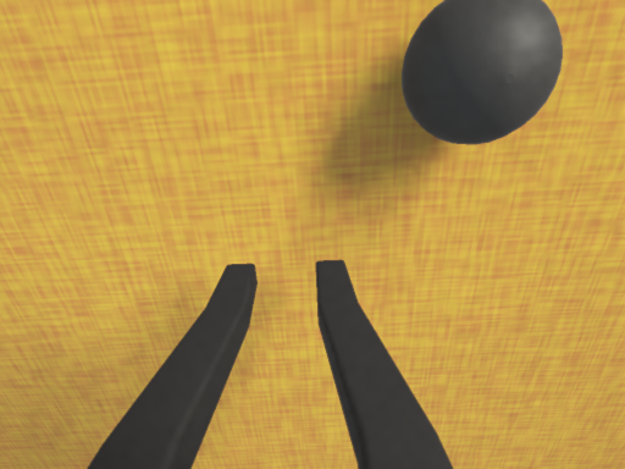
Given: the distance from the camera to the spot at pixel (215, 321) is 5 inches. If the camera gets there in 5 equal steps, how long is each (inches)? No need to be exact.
1
